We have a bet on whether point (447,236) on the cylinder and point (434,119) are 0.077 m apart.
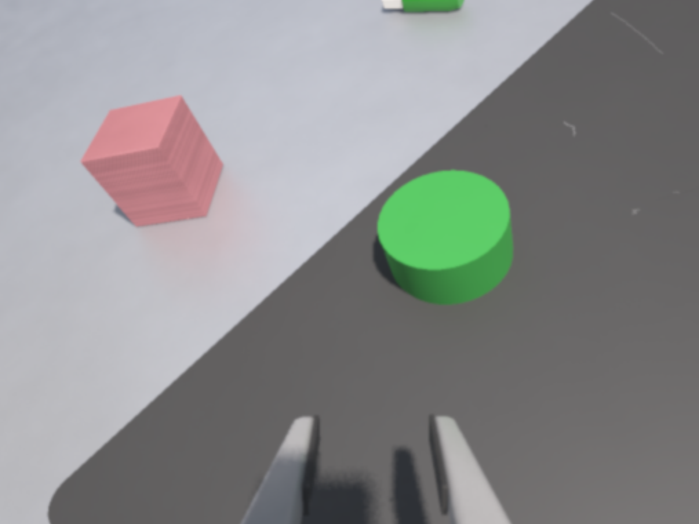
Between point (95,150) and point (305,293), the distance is 0.127 m.
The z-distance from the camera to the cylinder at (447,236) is 0.203 m.
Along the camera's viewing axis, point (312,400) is 0.204 m out.
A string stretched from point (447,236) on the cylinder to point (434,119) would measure 0.107 m.
